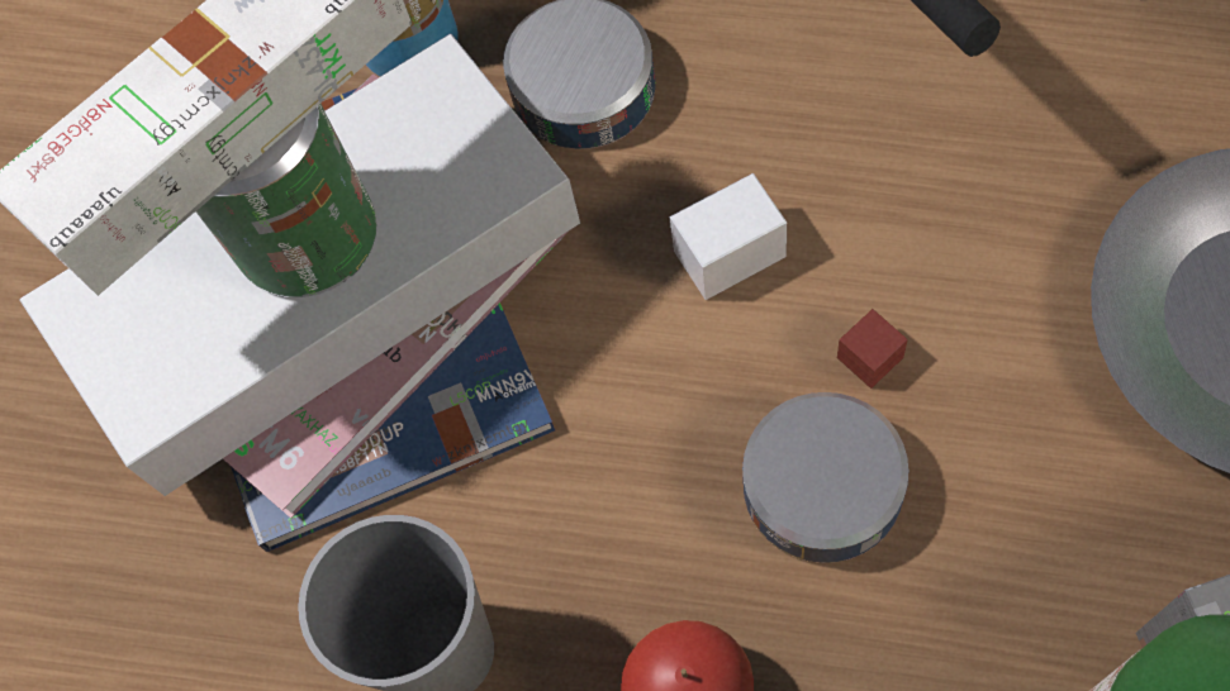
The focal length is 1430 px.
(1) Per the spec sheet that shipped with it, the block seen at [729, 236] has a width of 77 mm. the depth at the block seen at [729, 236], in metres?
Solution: 1.005 meters.
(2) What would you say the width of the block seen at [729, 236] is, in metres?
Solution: 0.077 meters wide.
